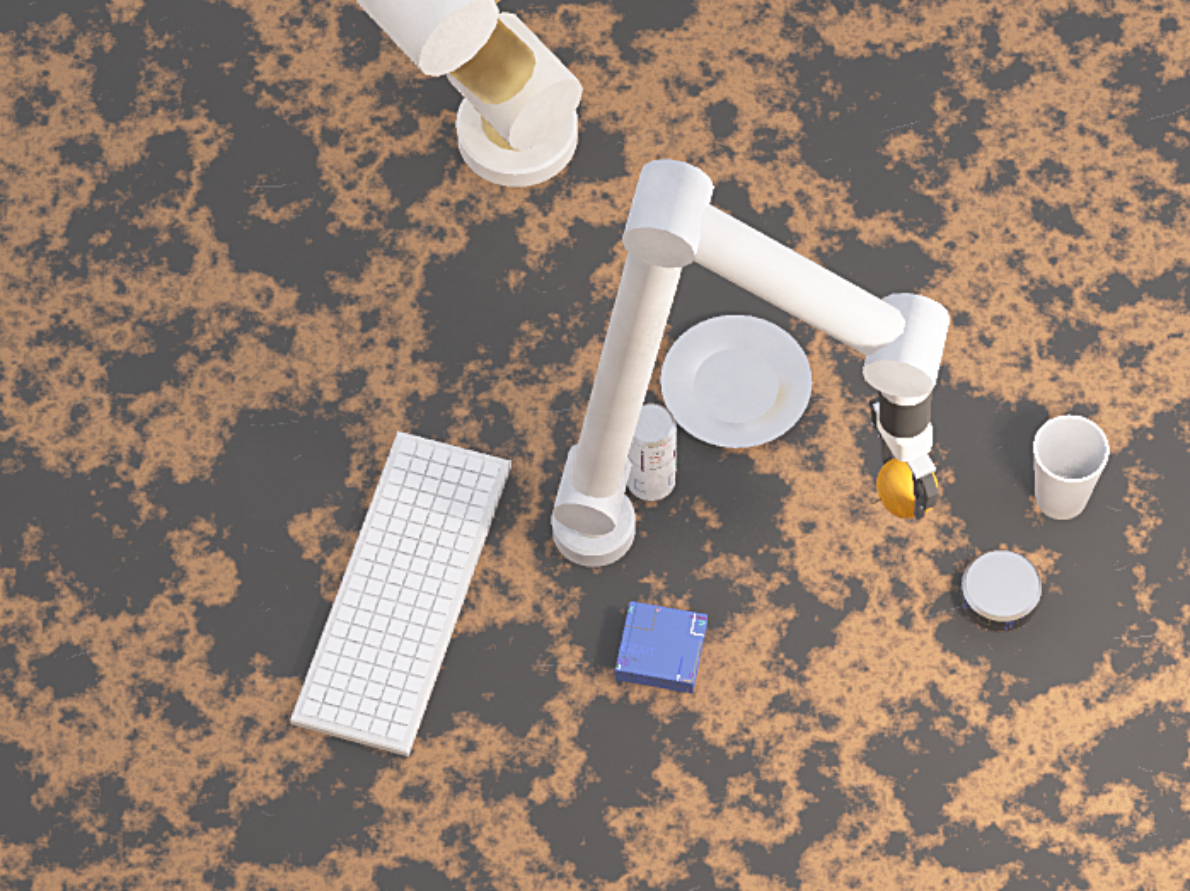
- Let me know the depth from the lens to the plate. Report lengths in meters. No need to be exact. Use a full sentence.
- The z-distance from the camera to the plate is 4 m.
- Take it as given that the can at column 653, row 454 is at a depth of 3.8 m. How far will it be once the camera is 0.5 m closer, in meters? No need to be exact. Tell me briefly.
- Going by the figure you gave, it's 3.3 m.
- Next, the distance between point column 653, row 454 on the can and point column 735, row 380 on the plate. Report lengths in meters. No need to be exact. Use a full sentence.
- Going straight from point column 653, row 454 on the can to point column 735, row 380 on the plate covers 0.2 m.
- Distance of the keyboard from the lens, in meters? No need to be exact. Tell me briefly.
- The depth at the keyboard is 3.8 m.
